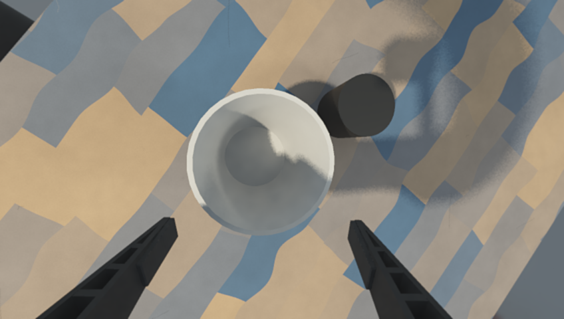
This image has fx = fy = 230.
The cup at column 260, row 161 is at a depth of 214 mm.
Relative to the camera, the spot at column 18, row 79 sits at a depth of 178 mm.
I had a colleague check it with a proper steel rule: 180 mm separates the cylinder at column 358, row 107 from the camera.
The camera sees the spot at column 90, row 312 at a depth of 71 mm.
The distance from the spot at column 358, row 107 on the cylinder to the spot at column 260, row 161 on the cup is 97 mm.
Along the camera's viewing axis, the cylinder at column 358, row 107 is 180 mm out.
